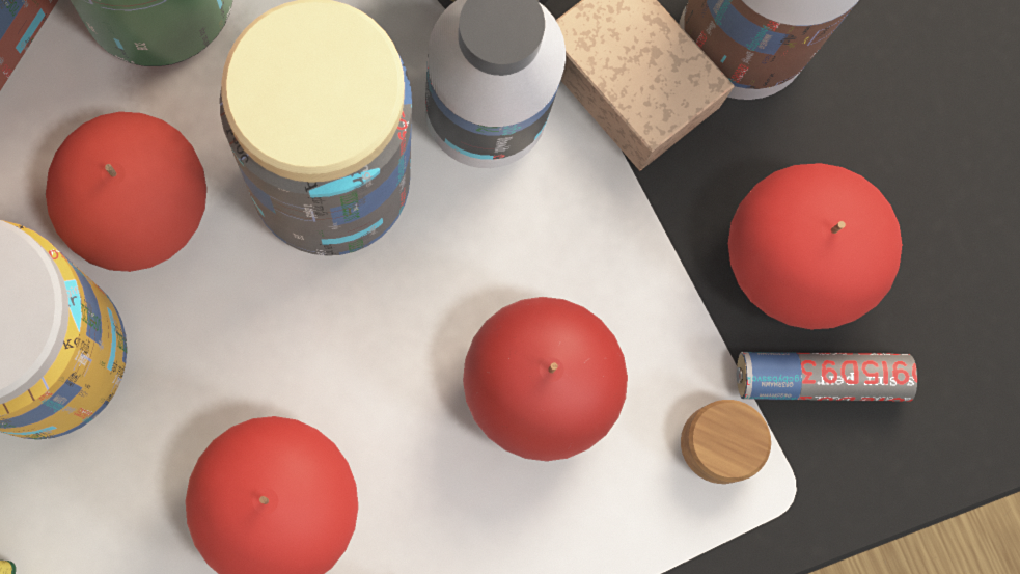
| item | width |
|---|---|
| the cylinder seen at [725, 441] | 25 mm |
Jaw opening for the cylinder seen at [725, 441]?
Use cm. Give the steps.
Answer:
Actual size ≈ 2.5 cm (from the question)
No estimate is needed, so the answer is 2.5 cm.
